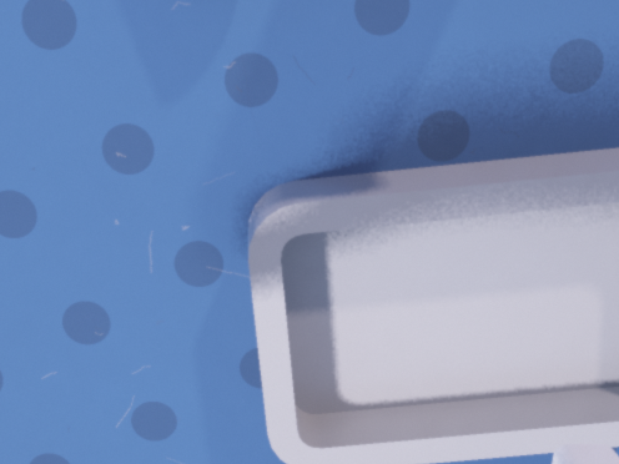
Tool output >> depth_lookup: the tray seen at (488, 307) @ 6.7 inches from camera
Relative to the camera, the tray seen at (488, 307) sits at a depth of 6.7 inches.
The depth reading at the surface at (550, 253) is 6.6 inches.
